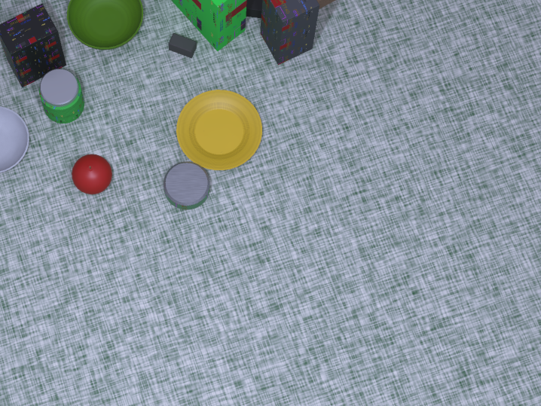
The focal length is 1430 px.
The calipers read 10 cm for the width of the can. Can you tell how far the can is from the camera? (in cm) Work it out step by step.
True span = 10.0 cm (your figure)
Endpoints: (164, 189), (209, 181)
Apparent span = sqrt((209 - 164)^2 + (189 - 181)^2) = 46 px
Depth = focal length * true span / apparent span = 1430 * 10.0 / 46 = 310.9 cm
